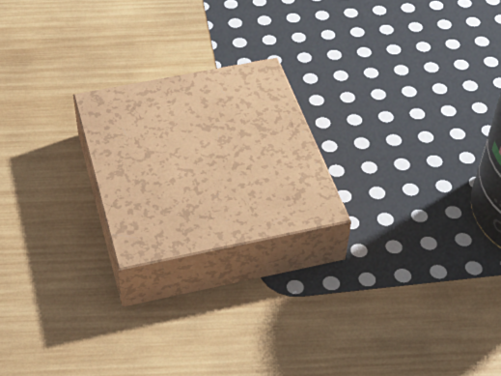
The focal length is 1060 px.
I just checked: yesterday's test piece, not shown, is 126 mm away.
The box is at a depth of 505 mm.
